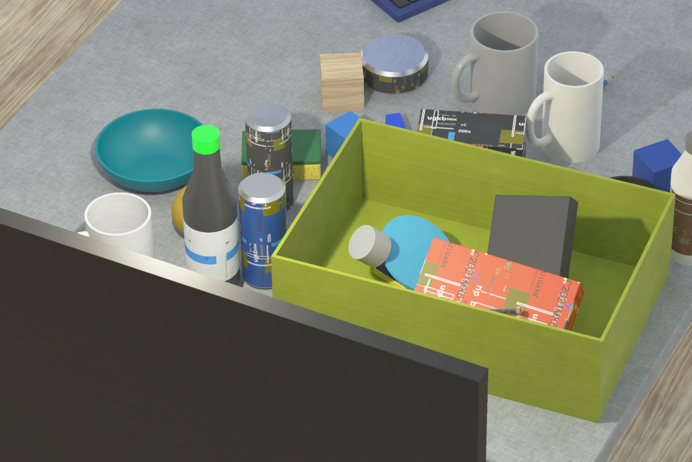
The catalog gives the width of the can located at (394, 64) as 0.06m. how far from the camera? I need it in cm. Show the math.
Physical size = 6.0 cm (your figure)
Endpoints: (362, 64), (427, 64)
Size in the image = 427 - 362 = 65 px
Focal length ≈ 2970 px
Distance = focal length · physical size / size in the image = 2970 · 6.0 / 65 = 274.2 cm
